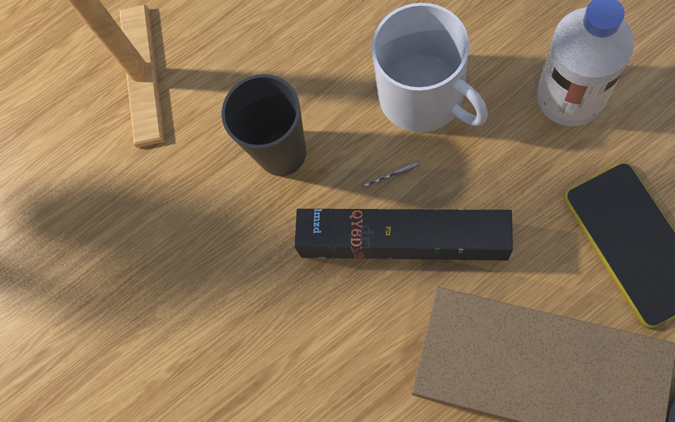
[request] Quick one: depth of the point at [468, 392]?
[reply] ~683 millimetres.
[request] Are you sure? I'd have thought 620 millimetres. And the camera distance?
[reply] ~683 millimetres.
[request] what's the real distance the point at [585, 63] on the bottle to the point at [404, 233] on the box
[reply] ~214 millimetres.
